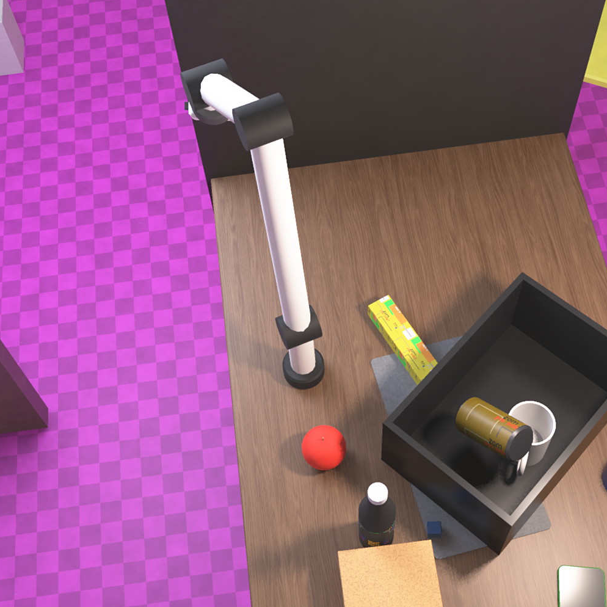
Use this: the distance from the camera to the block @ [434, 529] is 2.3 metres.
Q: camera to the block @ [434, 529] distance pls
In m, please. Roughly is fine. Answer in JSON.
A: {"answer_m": 2.3}
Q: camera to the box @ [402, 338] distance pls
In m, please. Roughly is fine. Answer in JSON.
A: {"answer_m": 2.5}
